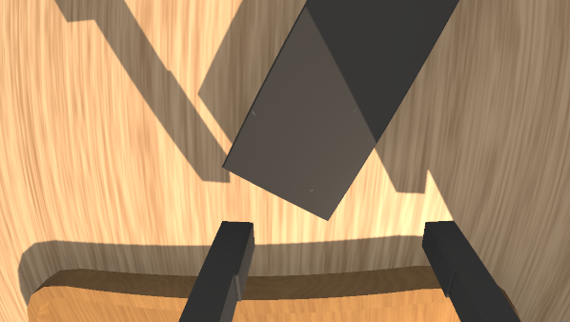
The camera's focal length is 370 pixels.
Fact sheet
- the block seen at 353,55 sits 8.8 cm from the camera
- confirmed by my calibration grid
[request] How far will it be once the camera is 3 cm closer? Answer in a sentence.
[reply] It works out to 5.8 cm.
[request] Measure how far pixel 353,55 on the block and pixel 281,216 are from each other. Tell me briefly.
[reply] Straight-line distance, pixel 353,55 on the block to pixel 281,216: 6.1 cm.
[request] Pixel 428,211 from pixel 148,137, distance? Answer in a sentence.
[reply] Taking depth into account, pixel 428,211 and pixel 148,137 are 9.9 cm apart.
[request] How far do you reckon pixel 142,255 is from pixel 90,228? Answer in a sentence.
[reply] The vector from pixel 142,255 to pixel 90,228 has a length of 2.6 cm.
